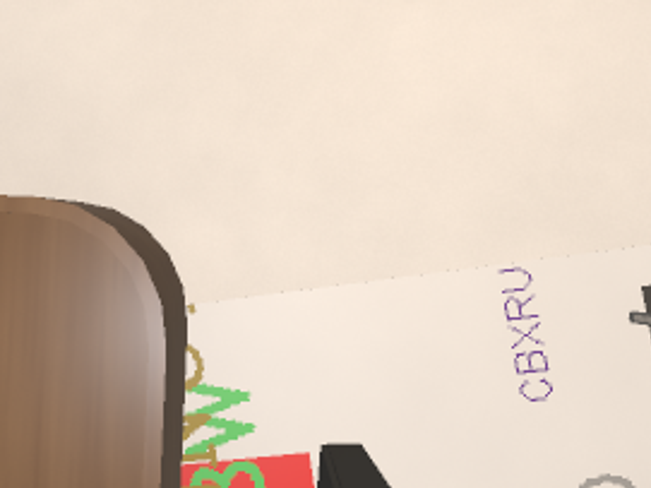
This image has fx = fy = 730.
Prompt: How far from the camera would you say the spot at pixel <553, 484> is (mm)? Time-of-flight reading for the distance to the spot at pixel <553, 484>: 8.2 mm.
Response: 8.2 mm can't be right. It looks like about 211 mm.

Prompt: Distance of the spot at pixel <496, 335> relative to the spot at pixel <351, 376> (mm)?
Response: 39 mm

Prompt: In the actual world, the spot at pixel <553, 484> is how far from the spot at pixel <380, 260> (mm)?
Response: 70 mm

